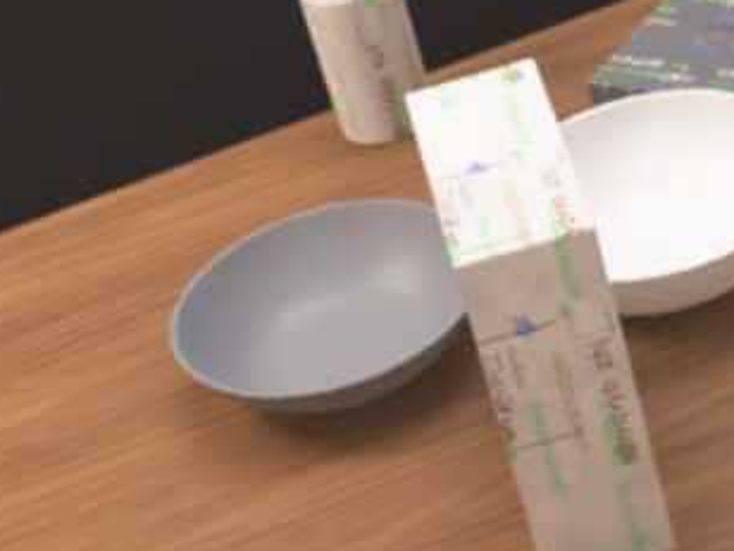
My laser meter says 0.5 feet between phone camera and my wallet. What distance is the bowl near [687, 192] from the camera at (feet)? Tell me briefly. Looks like 4.9 feet.
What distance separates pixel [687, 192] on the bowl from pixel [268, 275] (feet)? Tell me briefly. Around 0.8 feet.
